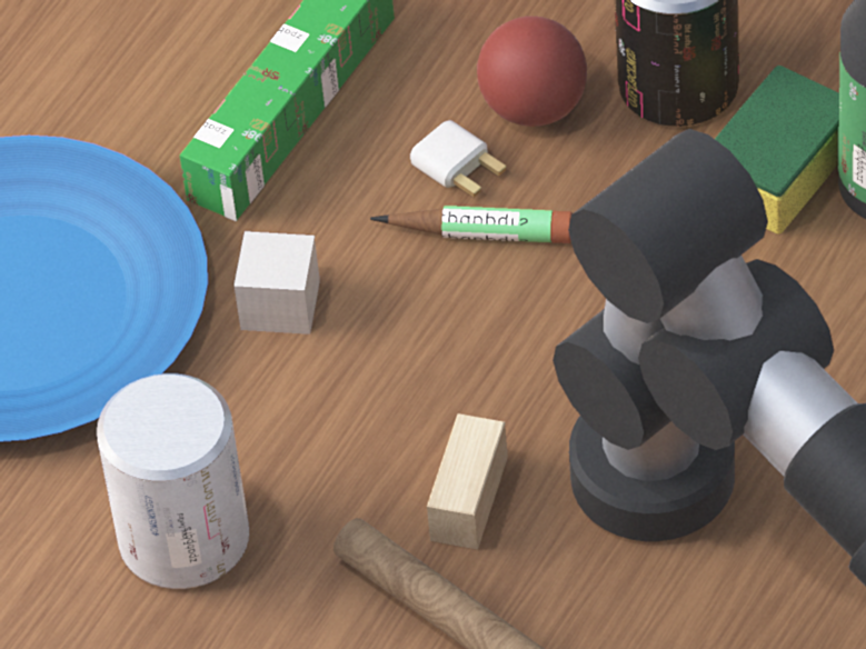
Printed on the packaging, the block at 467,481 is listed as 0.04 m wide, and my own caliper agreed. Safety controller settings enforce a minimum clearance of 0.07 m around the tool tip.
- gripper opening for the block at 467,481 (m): 0.04
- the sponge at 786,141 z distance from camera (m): 3.14
